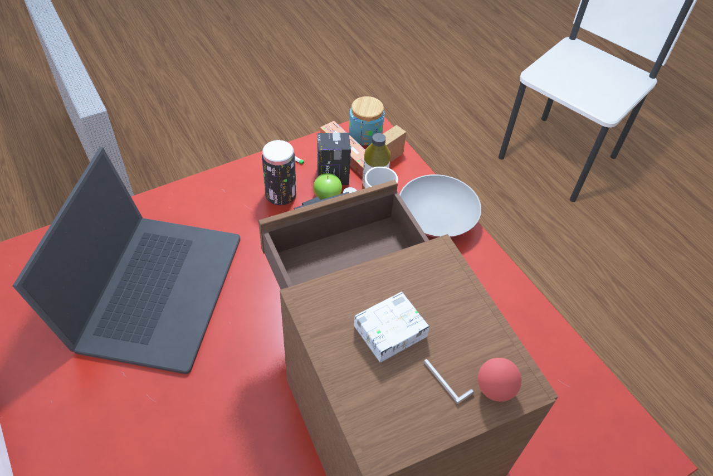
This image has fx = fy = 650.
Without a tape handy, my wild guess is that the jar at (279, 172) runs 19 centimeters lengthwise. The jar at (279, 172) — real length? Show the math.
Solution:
Distance from the camera: about 145.8 cm
Edges: (277, 140), (280, 204)
Span in pixels = sqrt((280 - 277)^2 + (204 - 140)^2) = 64 px
Real span = distance from the camera * span in pixels / focal length = 145.8 * 64 / 650 = 14.4 cm
